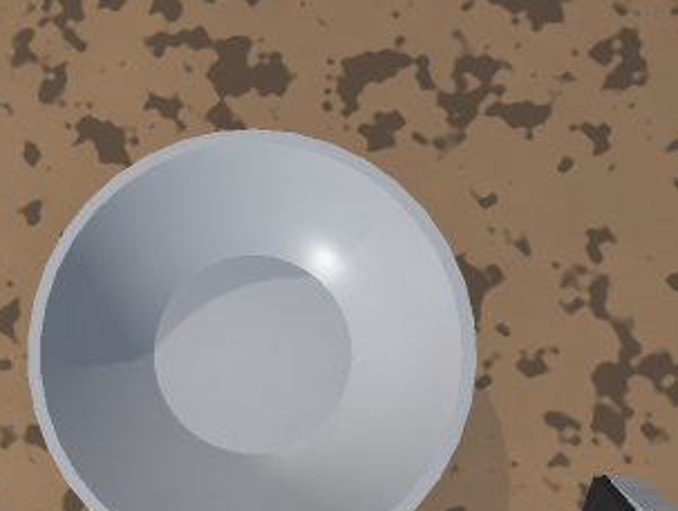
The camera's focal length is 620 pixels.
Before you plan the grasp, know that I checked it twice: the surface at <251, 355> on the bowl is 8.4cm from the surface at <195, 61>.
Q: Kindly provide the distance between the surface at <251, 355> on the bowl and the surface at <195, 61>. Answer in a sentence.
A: The segment joining the surface at <251, 355> on the bowl and the surface at <195, 61> has a length of 8.4cm.
